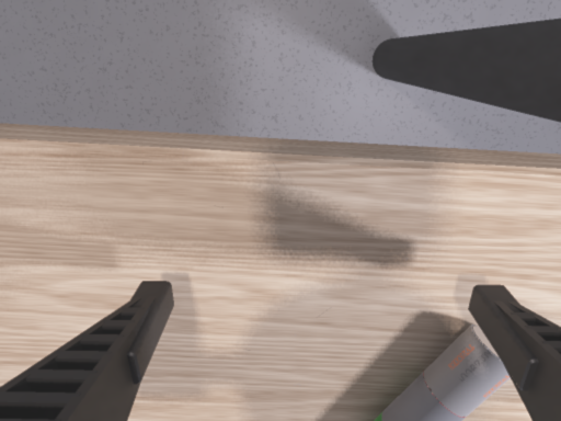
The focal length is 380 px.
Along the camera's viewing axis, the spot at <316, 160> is 0.129 m out.
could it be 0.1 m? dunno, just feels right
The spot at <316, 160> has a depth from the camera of 0.129 m.
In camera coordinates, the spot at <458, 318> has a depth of 0.153 m.
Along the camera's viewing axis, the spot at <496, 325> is 0.109 m out.
